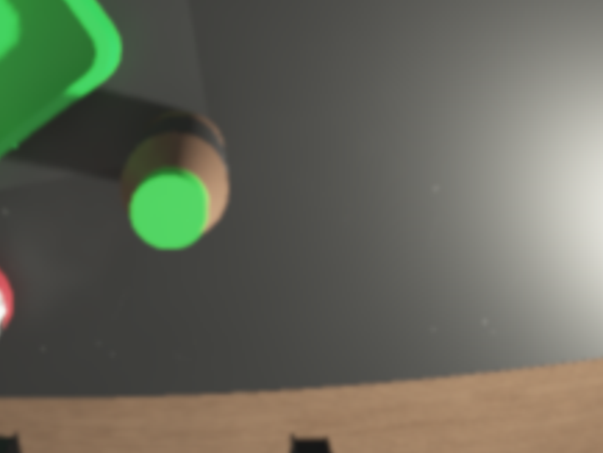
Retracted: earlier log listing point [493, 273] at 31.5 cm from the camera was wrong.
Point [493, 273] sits 38.8 cm from the camera.
